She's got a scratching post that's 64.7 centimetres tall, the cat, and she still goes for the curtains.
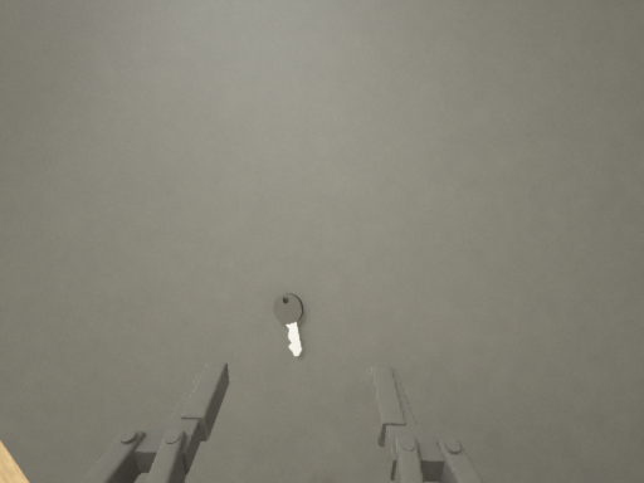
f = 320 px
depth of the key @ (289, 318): 19.9 centimetres
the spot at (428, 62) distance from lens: 18.5 centimetres
